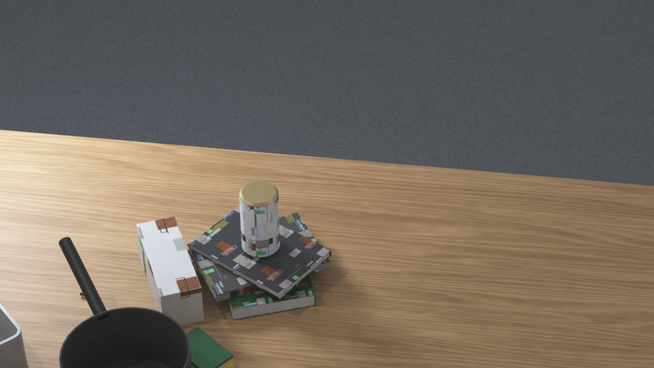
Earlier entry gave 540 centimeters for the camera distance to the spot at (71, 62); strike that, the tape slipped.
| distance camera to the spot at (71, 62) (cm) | 457 |
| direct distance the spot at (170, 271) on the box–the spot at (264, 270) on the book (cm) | 16 |
